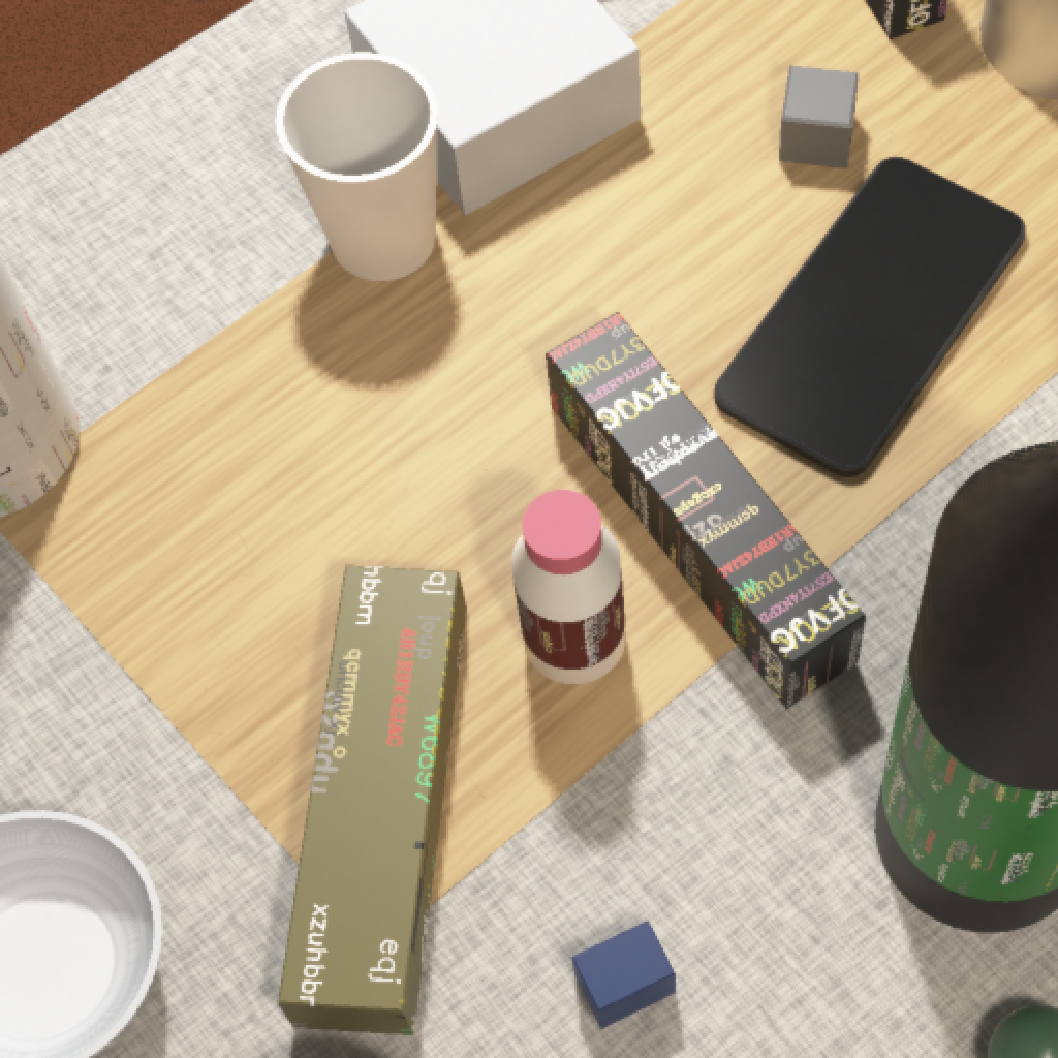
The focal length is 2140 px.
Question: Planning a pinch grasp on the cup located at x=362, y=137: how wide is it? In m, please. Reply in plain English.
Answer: The width of the cup located at x=362, y=137 is 0.06 meters.

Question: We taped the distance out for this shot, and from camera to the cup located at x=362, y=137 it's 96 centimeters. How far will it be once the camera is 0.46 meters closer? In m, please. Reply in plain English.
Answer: It works out to 0.5 meters.

